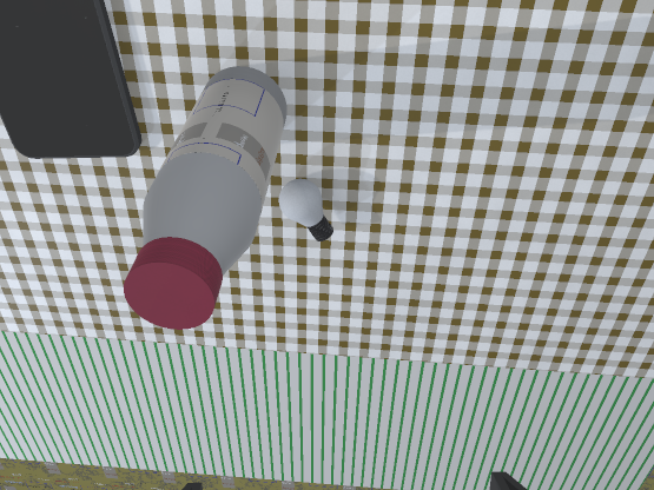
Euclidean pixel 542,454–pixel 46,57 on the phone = 0.43 meters
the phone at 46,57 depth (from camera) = 0.29 meters
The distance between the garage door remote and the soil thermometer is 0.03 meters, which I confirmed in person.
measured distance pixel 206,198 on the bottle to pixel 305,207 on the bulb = 0.11 meters
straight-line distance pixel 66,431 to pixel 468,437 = 0.33 meters
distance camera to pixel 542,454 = 0.47 meters
